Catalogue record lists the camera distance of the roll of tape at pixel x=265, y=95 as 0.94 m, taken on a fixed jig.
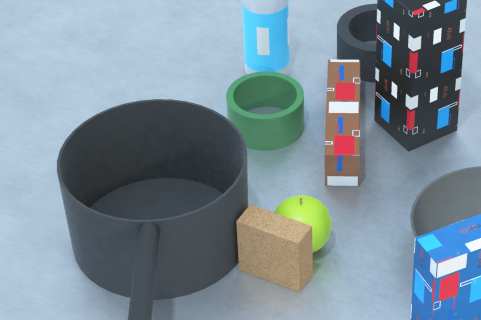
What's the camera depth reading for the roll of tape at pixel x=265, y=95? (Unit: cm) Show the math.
Depth ~ 94.0 cm, as given
Answer: 94.0 cm
